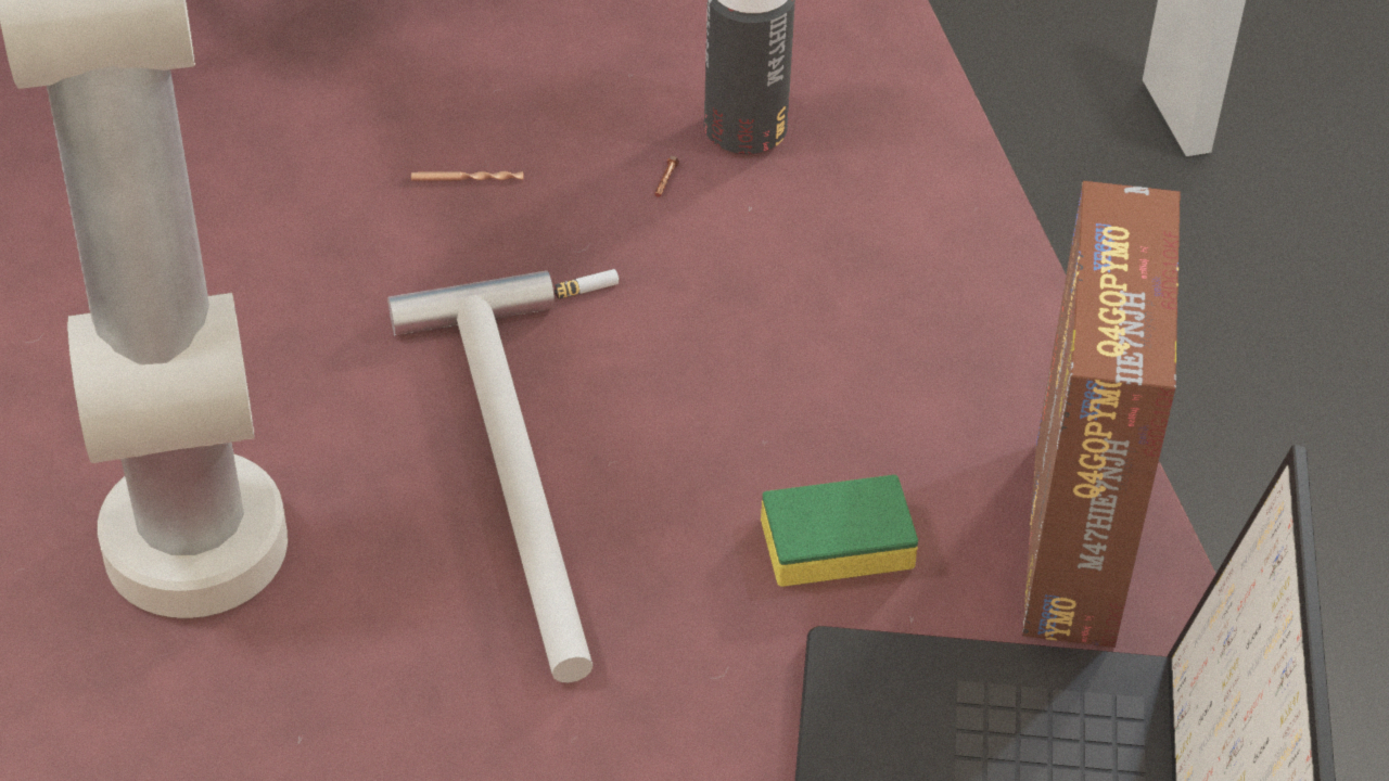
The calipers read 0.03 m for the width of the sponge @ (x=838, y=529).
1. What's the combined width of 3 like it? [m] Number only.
0.09
